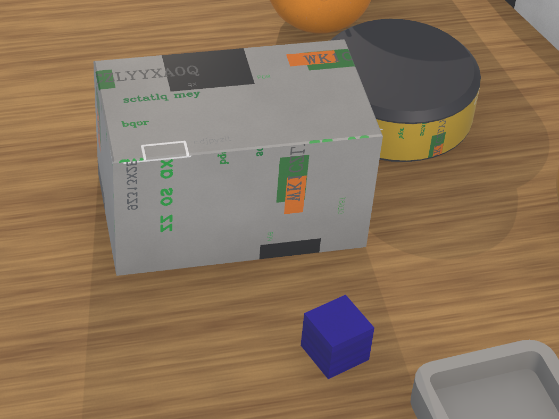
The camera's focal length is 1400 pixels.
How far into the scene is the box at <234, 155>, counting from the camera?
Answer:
622 millimeters.
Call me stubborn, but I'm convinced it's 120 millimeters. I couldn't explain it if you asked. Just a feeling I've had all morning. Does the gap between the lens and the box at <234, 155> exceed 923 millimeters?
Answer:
Nope.
